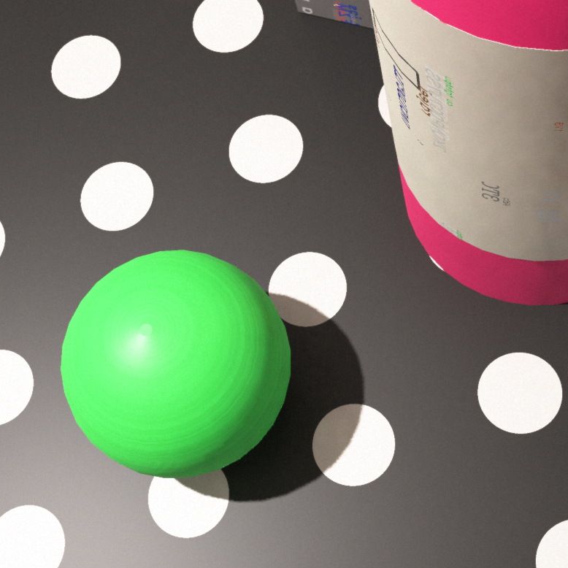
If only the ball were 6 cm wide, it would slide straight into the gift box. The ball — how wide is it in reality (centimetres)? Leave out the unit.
6.4
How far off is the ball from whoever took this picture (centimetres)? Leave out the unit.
31
